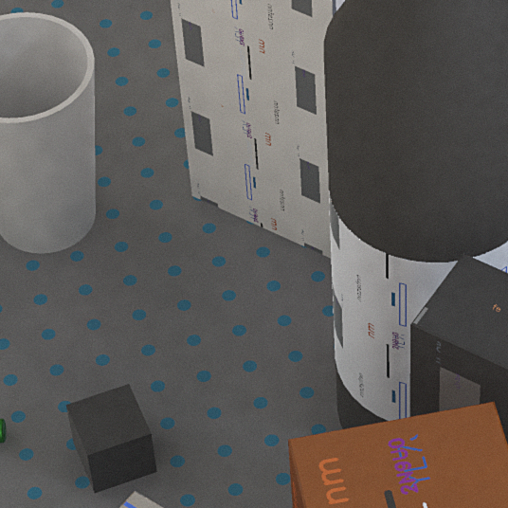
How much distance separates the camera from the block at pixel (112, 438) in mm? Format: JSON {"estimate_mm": 1020}
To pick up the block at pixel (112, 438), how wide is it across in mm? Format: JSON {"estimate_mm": 33}
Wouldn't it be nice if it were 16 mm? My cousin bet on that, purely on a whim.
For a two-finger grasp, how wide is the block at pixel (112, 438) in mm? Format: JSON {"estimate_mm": 33}
